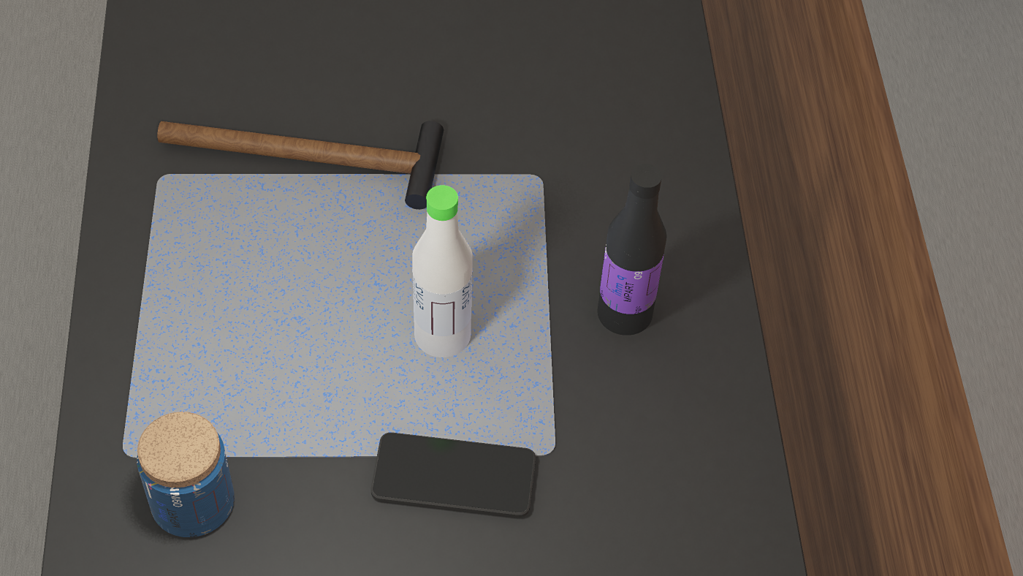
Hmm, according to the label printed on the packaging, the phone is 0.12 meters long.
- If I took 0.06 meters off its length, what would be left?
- 0.06 meters
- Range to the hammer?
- ~1.41 meters
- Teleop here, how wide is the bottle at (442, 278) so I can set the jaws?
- ~0.04 meters
